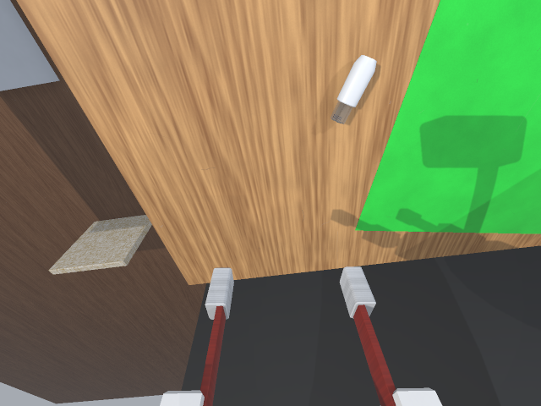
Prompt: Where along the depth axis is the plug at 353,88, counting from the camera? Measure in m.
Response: 0.17 meters

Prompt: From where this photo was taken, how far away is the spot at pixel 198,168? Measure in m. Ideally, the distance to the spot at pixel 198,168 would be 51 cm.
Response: 0.221 meters

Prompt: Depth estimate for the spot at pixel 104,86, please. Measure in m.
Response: 0.177 meters

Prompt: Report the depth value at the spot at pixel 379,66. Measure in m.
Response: 0.174 meters

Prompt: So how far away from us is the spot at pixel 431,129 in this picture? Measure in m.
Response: 0.204 meters

